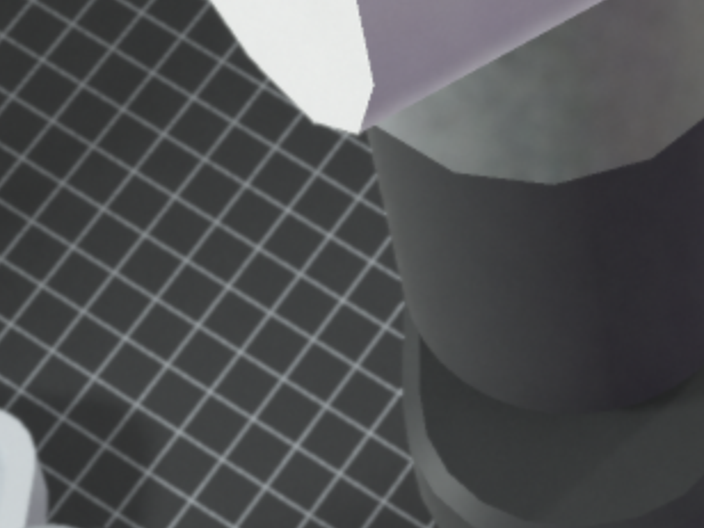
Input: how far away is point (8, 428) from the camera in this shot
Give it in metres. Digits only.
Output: 0.852
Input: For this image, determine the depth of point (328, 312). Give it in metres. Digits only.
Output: 0.903
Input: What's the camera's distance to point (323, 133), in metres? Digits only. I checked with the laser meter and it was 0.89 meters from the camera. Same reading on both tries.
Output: 0.89
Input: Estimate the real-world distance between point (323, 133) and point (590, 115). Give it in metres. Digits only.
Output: 0.506
